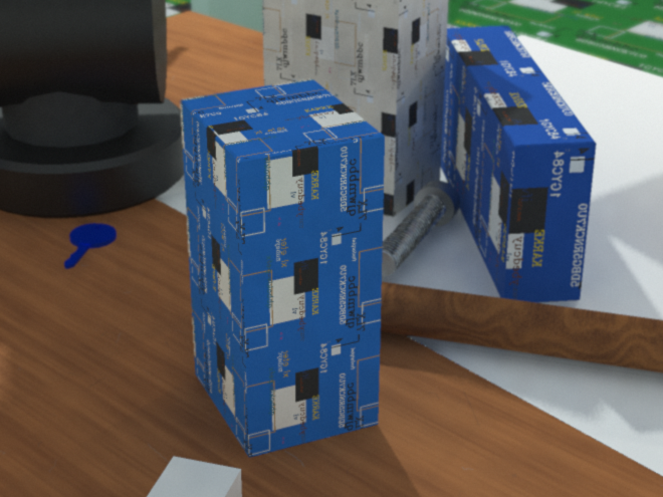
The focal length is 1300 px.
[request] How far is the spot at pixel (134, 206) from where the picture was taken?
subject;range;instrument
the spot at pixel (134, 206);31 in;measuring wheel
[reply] 31 in
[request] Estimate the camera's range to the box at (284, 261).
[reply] 21 in
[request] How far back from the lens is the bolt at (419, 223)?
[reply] 29 in
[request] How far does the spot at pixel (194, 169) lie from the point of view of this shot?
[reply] 22 in
